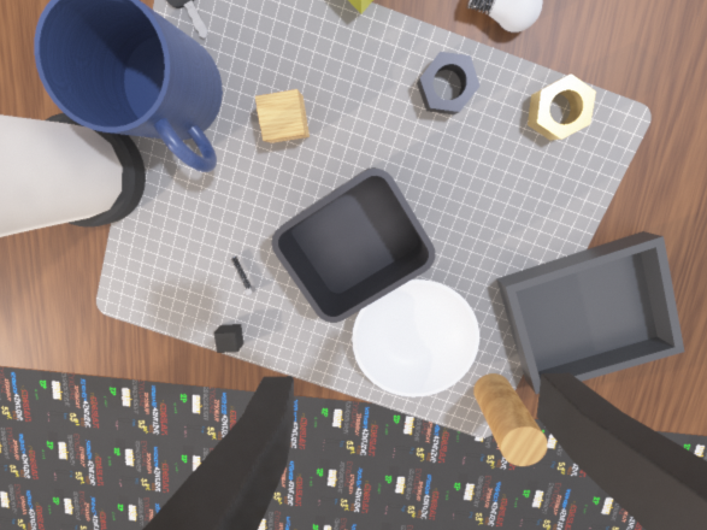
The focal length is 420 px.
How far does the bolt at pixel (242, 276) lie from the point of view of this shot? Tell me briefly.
Approximately 36.2 centimeters.

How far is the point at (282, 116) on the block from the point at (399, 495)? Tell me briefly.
~135.3 centimeters

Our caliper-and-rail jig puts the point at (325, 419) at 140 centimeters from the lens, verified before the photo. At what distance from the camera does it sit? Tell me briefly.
It's 140 centimeters away.

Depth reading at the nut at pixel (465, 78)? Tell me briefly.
The camera is 34.2 centimeters from the nut at pixel (465, 78).

